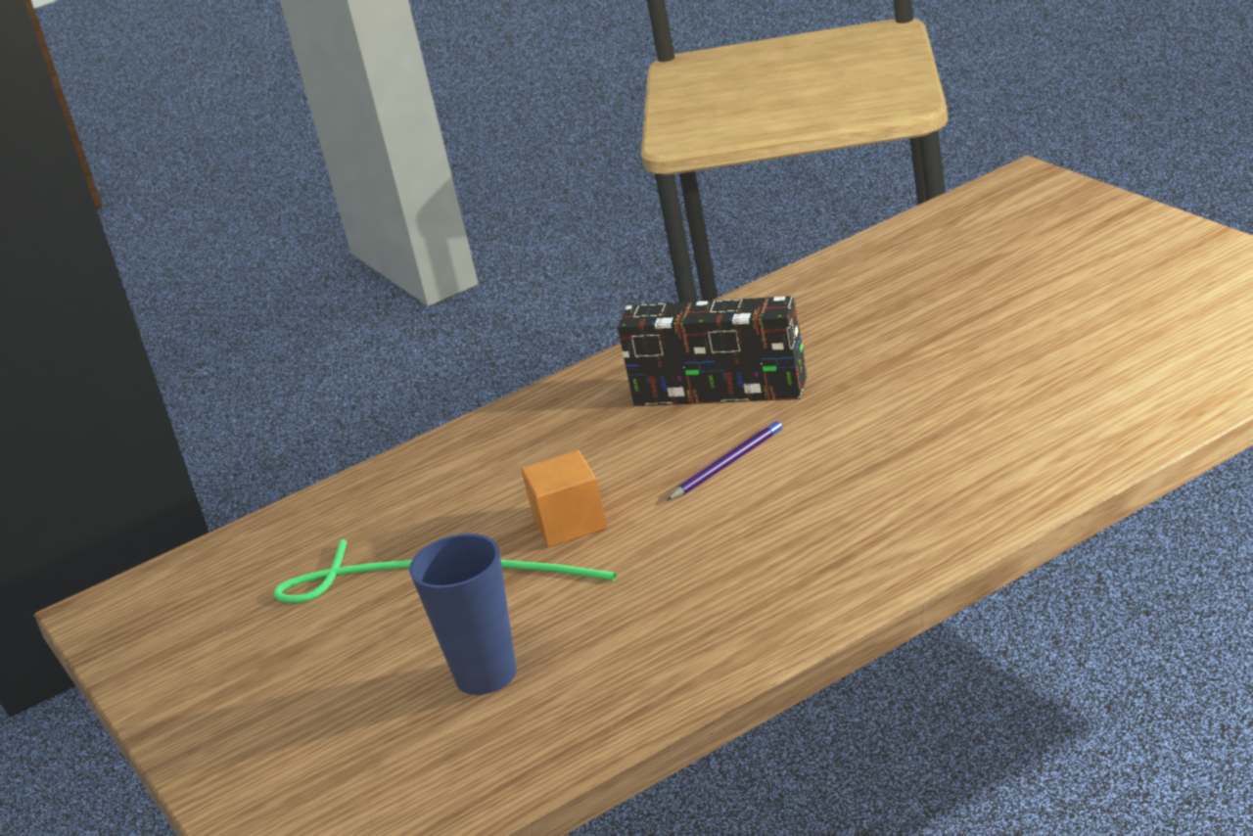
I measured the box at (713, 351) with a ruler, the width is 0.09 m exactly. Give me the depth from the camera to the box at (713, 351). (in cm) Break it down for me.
Physical size = 9.0 cm (as stated)
Edges: (709, 300), (715, 402)
Apparent size = √((715 - 709)² + (402 - 300)²) = 102 px
Focal length ≈ 1980 px
Distance from the camera = focal length · physical size / apparent size = 1980 · 9.0 / 102 = 174.7 cm
